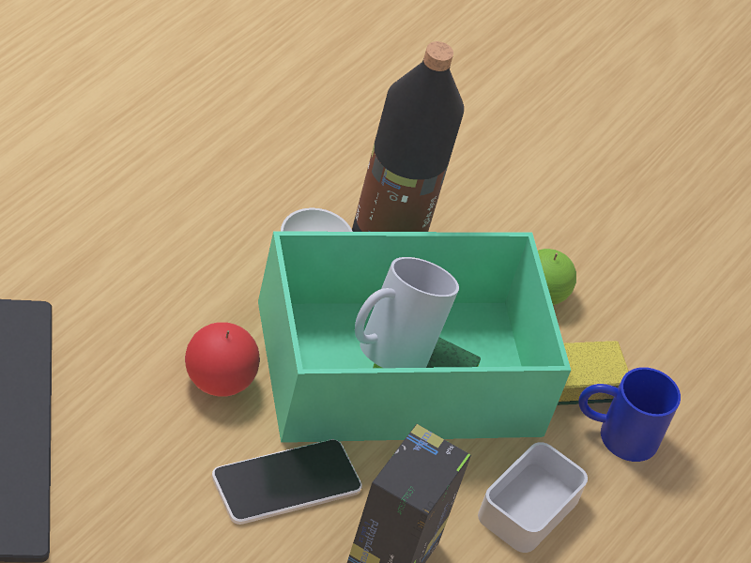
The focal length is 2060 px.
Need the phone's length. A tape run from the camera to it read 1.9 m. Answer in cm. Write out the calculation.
Distance = 190.0 cm (as stated)
Edges: (221, 497), (351, 464)
Span in pixels = √((351 − 221)² + (497 − 464)²) = 134 px
Actual span = distance × span in pixels ÷ focal length = 190.0 × 134 ÷ 2060 = 12.4 cm
